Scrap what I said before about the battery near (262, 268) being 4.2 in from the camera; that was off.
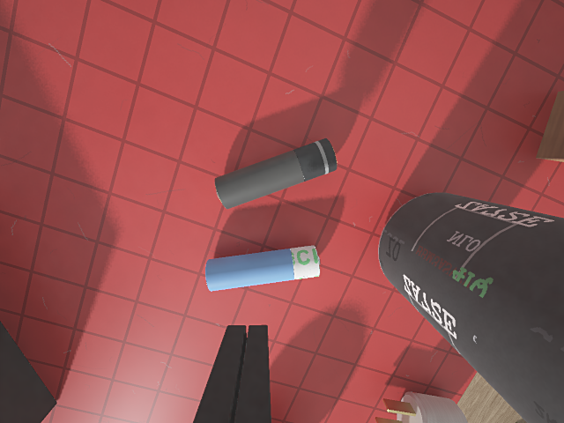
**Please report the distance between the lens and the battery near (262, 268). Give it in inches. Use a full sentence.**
Measured from the camera, the battery near (262, 268) is 4.4 in away.

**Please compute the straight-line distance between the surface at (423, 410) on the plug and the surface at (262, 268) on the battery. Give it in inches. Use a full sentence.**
The surface at (423, 410) on the plug and the surface at (262, 268) on the battery are 4.6 in apart.

